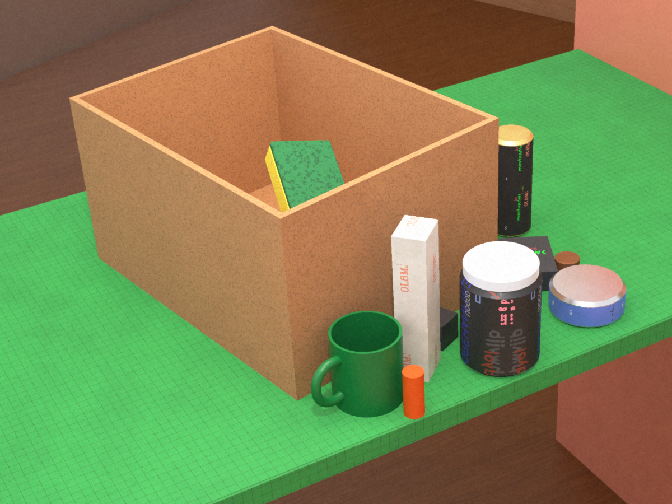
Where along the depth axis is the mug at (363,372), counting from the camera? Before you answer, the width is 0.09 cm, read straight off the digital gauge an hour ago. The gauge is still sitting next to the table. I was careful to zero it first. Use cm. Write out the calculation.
0.09 cm can't be right, so I'll go by the picture.
Real span ~ 8.5 cm
Edges: (322, 363), (403, 364)
Apparent span = sqrt((403 - 322)**2 + (364 - 363)**2) = 81 px
Focal length ~ 1250 px
Distance = focal length * real span / apparent span = 1250 * 8.5 / 81 = 131.2 cm
